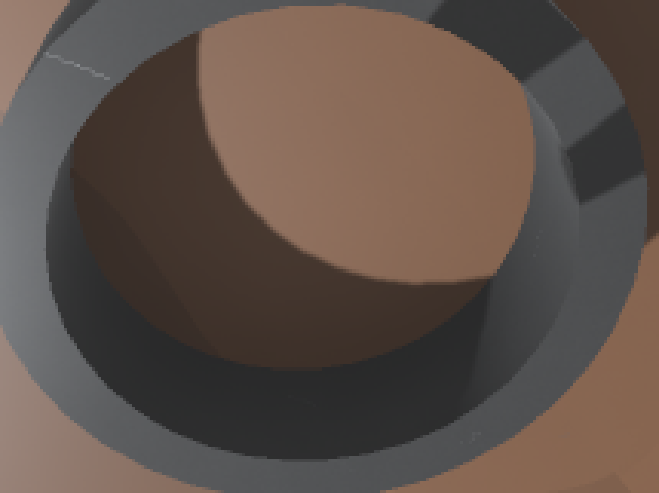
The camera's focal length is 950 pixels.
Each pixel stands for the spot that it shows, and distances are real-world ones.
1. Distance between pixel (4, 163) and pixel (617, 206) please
8.4 centimeters
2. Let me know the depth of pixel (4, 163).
12.3 centimeters
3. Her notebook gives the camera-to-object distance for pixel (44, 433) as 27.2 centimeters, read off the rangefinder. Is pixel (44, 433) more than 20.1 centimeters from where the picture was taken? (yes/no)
yes
